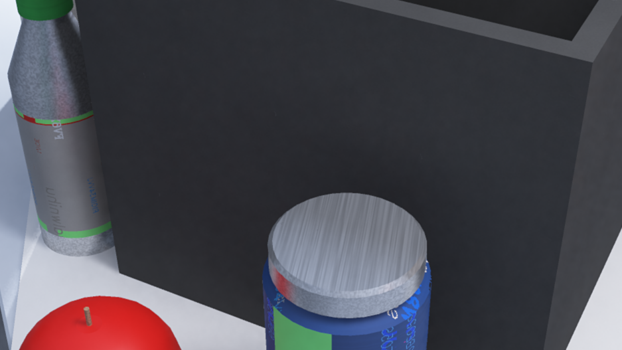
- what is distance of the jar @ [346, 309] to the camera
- roughly 0.43 metres
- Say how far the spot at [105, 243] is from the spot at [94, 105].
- roughly 0.12 metres
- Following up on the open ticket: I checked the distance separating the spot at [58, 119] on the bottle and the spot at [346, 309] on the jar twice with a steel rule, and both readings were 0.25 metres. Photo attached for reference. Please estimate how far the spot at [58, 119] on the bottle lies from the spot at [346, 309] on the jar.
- 0.25 metres
